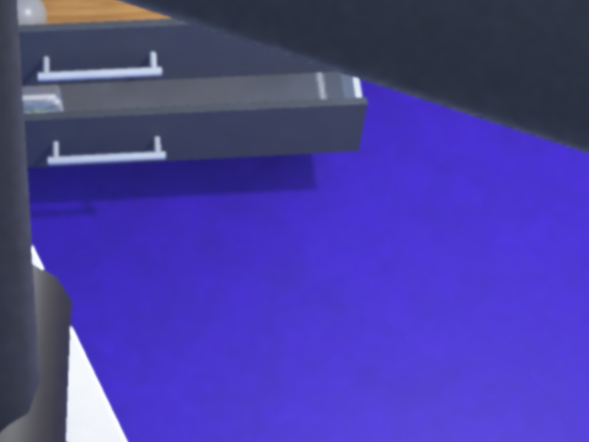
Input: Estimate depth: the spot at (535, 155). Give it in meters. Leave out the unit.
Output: 2.09
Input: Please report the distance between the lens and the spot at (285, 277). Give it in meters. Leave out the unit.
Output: 1.94
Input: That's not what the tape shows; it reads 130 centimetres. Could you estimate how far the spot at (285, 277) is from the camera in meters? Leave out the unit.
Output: 1.3
